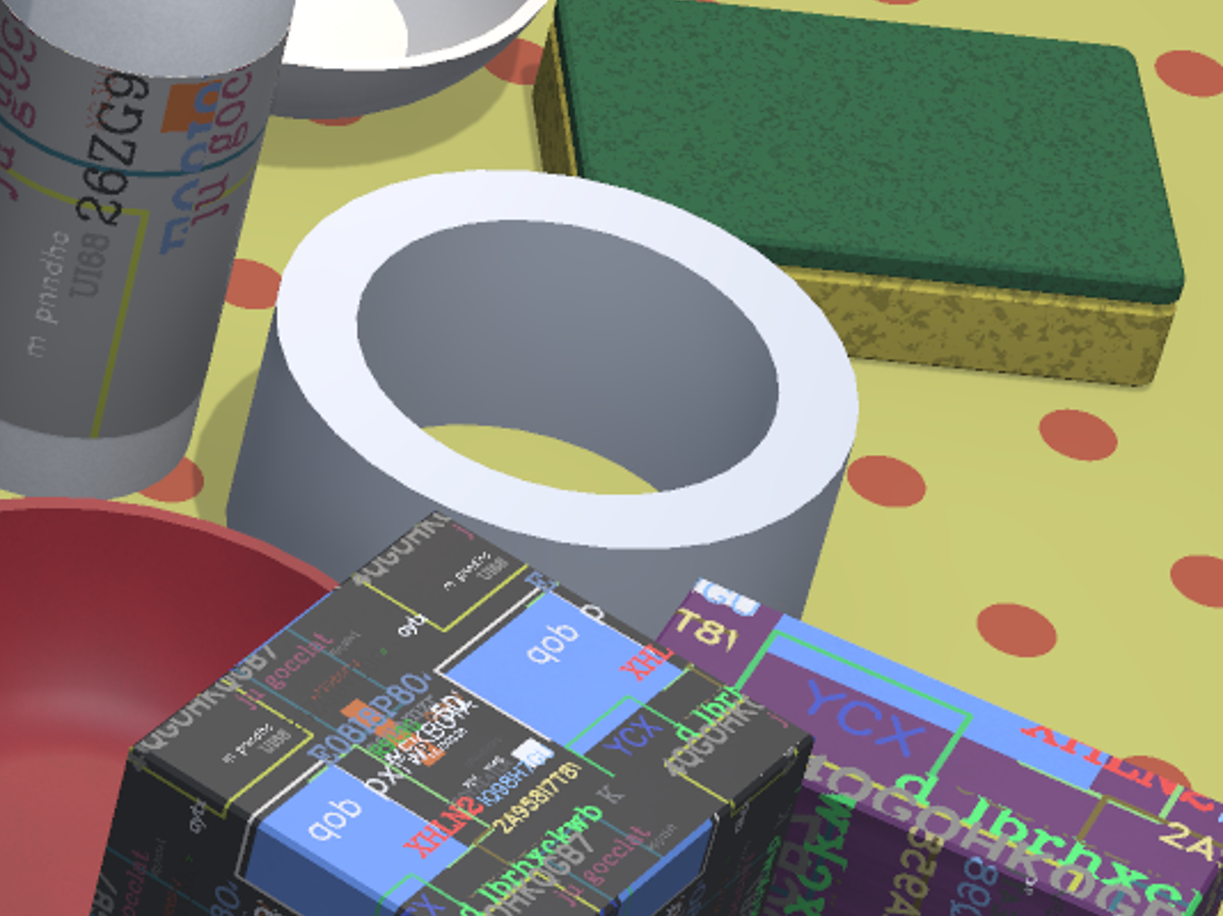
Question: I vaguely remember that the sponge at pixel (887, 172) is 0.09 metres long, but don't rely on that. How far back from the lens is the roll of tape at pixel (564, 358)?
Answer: ~1.75 metres

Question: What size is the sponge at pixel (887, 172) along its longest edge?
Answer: ~0.12 metres

